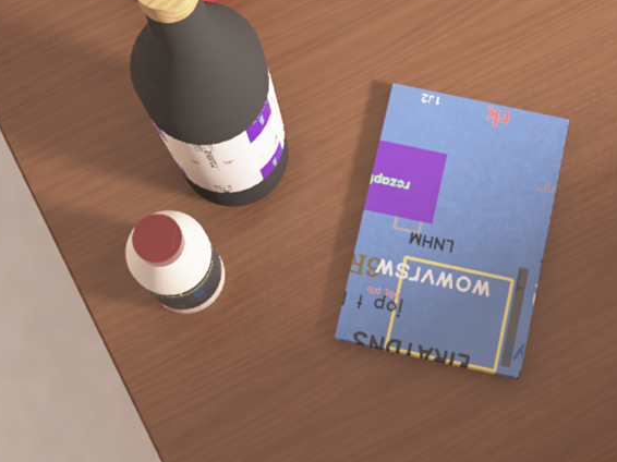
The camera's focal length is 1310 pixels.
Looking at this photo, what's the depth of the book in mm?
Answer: 894 millimetres
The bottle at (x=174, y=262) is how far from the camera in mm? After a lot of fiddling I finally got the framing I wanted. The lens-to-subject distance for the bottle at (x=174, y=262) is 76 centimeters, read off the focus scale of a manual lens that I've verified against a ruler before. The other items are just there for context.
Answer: 760 millimetres
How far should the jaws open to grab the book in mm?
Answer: 120 millimetres
